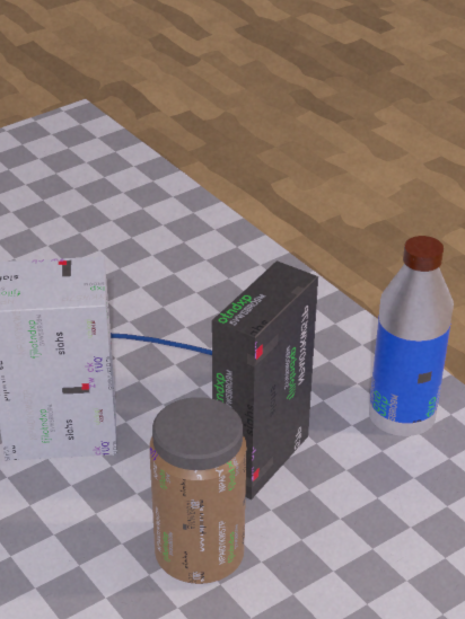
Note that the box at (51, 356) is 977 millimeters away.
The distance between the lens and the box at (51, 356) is 977 millimeters.
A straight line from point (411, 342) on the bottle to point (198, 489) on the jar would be 238 millimeters long.
